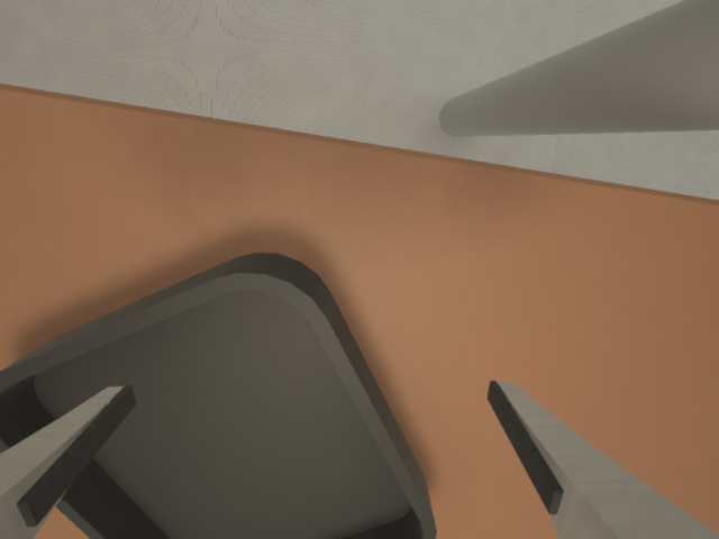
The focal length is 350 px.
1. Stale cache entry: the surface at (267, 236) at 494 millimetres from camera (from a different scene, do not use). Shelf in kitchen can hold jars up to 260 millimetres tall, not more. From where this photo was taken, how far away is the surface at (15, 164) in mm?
135 millimetres
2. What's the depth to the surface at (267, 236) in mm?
147 millimetres
